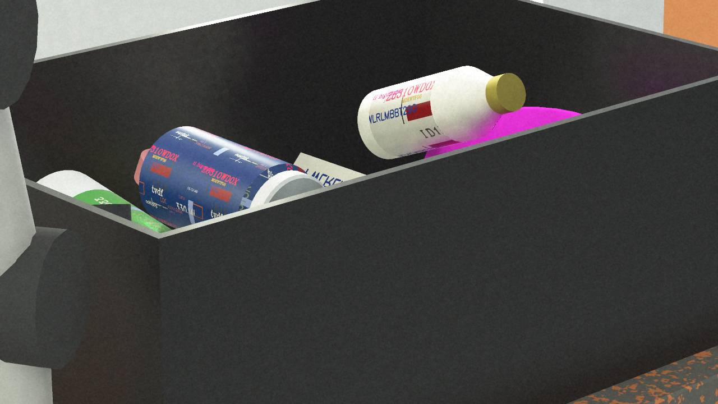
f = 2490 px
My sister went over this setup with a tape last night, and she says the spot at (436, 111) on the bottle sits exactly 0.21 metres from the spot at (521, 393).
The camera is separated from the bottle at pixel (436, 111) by 1.64 metres.
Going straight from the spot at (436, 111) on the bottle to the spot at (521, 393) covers 0.21 metres.
